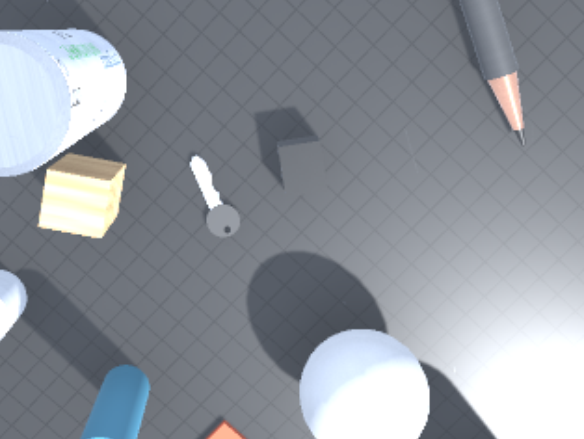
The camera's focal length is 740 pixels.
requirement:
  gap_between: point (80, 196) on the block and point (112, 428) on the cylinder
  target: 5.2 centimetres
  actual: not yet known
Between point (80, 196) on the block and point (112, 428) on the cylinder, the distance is 11.3 centimetres.
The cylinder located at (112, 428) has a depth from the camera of 36.4 centimetres.
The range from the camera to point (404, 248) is 42 centimetres.
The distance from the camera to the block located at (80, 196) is 35.4 centimetres.
